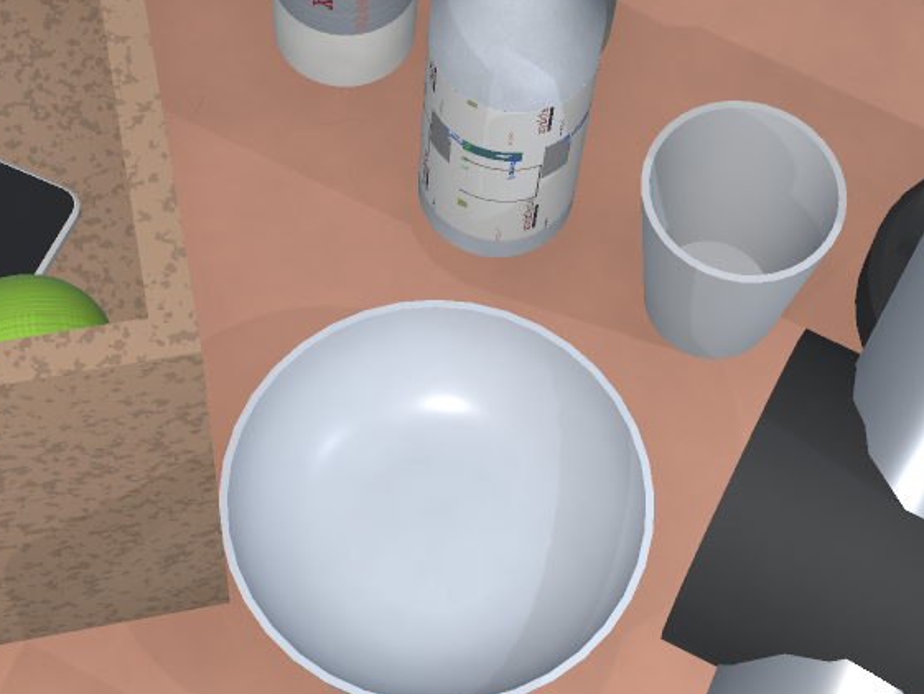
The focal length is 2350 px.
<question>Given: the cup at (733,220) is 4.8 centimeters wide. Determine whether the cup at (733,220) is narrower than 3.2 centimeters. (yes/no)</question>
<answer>no</answer>
